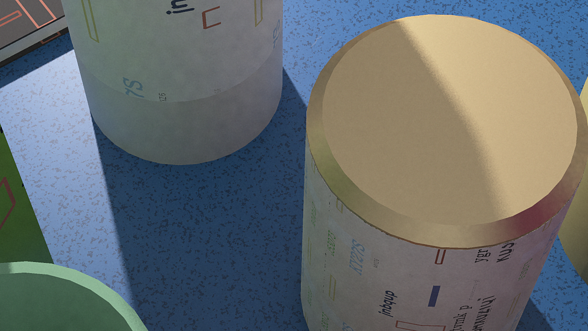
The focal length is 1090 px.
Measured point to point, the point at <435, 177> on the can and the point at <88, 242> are 159mm apart.
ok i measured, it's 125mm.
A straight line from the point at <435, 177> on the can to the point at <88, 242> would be 125mm long.
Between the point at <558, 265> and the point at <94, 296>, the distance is 147mm.
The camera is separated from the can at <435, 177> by 215mm.
